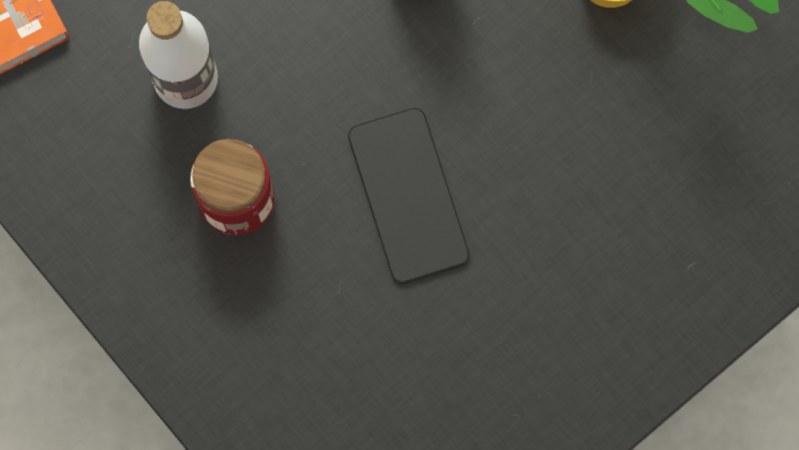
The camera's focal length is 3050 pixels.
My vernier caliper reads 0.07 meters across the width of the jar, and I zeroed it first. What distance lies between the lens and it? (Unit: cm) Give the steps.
Physical span = 7.0 cm (as stated)
Edges: (196, 199), (268, 175)
Span in pixels = sqrt((268 - 196)^2 + (199 - 175)^2) = 76 px
Depth = focal length * physical span / span in pixels = 3050 * 7.0 / 76 = 280.9 cm
